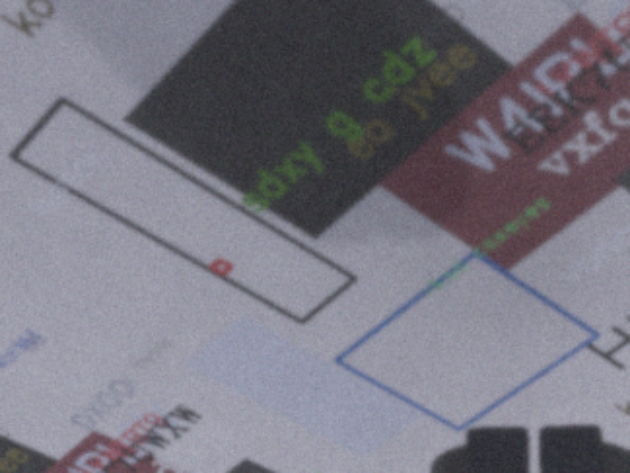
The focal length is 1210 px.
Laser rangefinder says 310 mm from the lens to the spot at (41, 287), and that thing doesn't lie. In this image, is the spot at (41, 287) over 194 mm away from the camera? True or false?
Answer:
true
